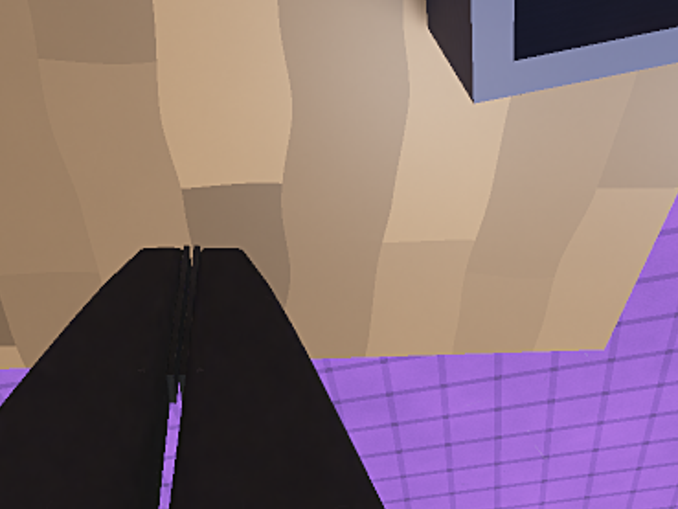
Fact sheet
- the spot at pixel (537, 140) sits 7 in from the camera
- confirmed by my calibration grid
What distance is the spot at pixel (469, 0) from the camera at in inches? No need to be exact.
about 4 in
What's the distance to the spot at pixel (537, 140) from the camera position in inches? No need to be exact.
7 in
